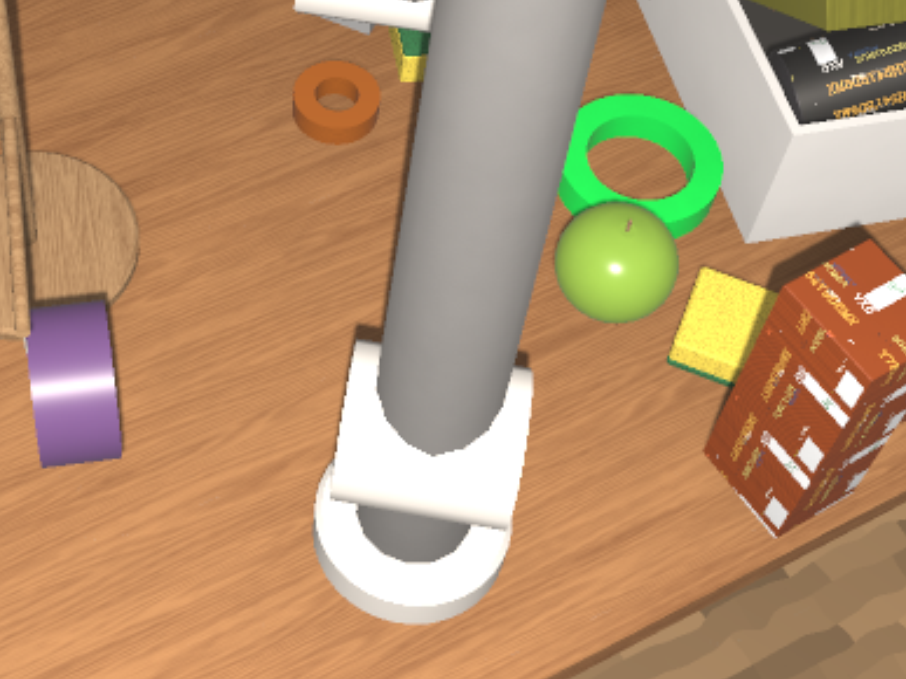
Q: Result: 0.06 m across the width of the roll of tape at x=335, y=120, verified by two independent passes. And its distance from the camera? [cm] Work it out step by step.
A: Real size = 6.0 cm (from the question)
Edges: (293, 103), (378, 103)
Apparent size = 378 - 293 = 85 px
Focal length ~ 1740 px
Depth = focal length * real size / apparent size = 1740 * 6.0 / 85 = 122.8 cm
